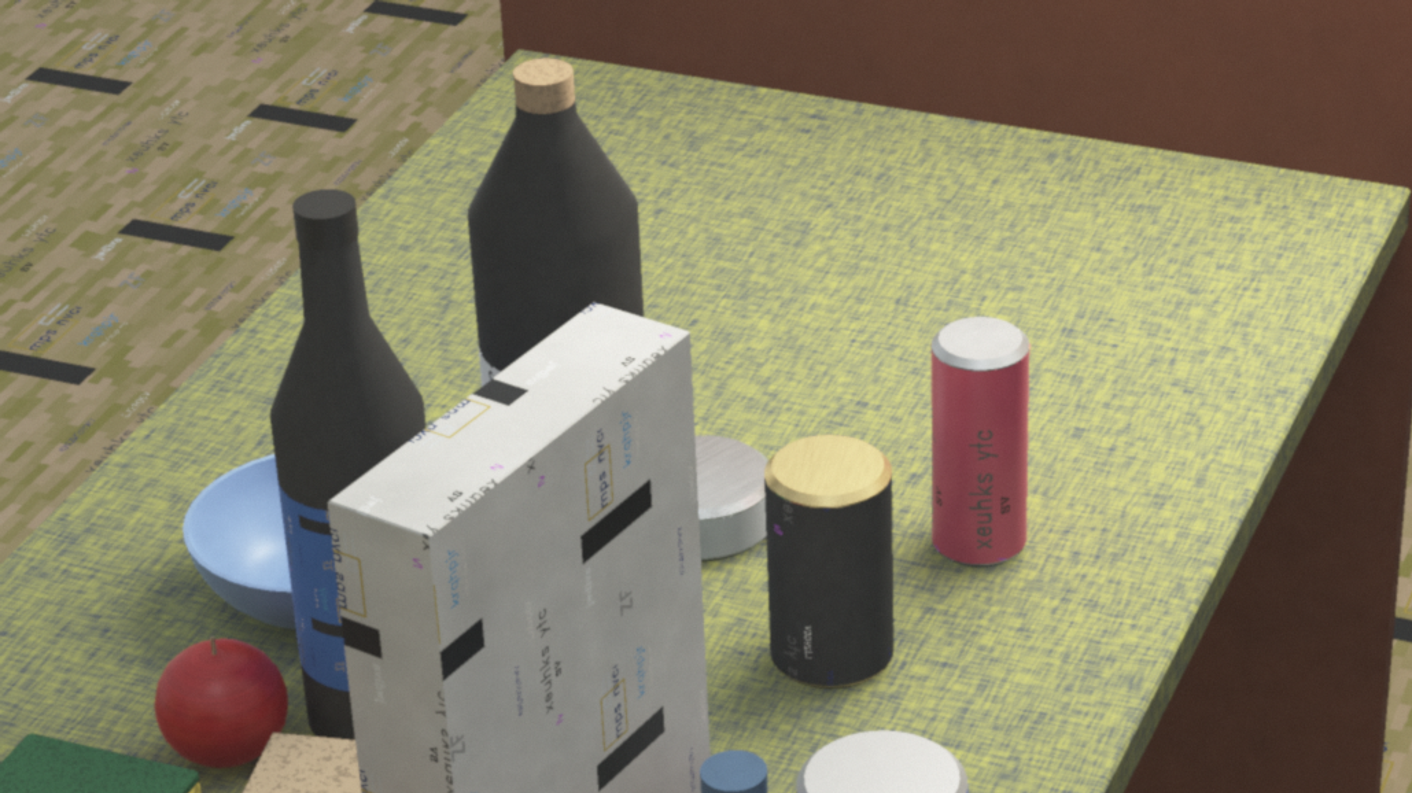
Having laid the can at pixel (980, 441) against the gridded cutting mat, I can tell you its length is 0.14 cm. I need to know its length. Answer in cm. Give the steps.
0.14 cm can't be right, so I'll go by the picture.
Depth ≈ 196.0 cm
Edge pixels: (980, 317), (980, 567)
Apparent size = 567 − 317 = 250 px
Focal length ≈ 3590 px
Actual size = depth × apparent size / focal length = 196.0 × 250 / 3590 = 13.6 cm
